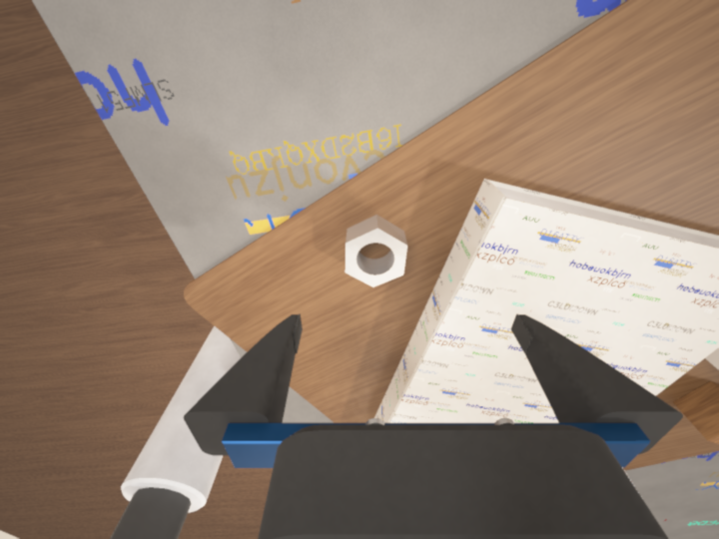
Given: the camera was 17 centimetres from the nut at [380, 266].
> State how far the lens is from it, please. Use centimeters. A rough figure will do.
17
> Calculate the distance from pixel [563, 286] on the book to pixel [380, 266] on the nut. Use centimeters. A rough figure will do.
9
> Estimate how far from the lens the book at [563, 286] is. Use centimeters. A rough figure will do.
15
